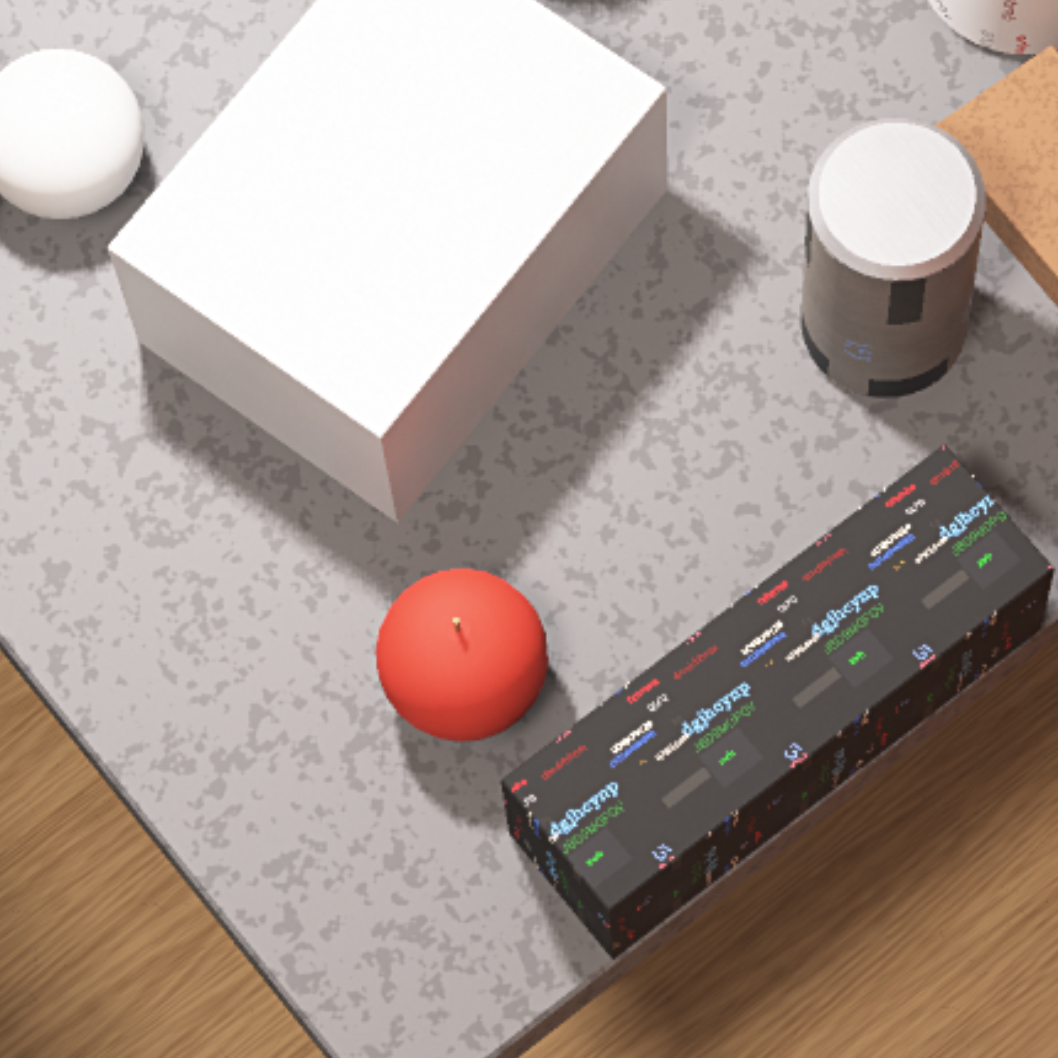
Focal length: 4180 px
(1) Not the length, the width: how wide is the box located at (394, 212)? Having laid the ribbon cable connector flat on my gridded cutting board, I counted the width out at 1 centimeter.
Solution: 19 centimeters
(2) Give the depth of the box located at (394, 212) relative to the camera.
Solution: 158 centimeters
